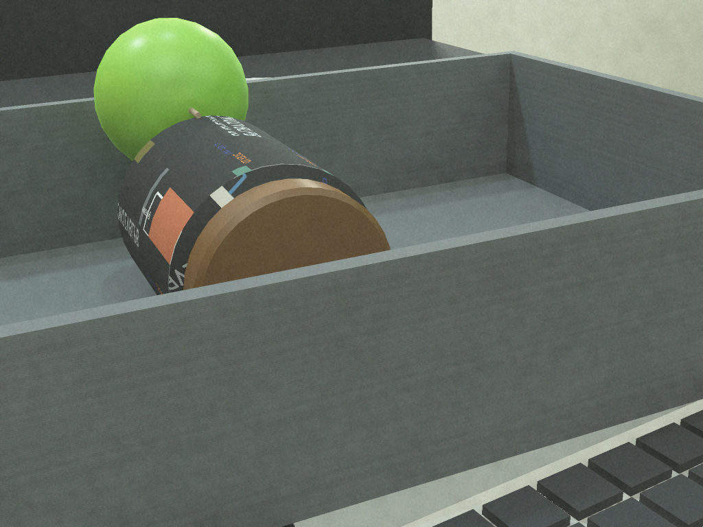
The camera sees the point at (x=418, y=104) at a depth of 53 centimetres.
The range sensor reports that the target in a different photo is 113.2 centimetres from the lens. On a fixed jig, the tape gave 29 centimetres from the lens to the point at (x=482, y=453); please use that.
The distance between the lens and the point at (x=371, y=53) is 100.6 centimetres.
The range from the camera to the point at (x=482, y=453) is 29 centimetres.
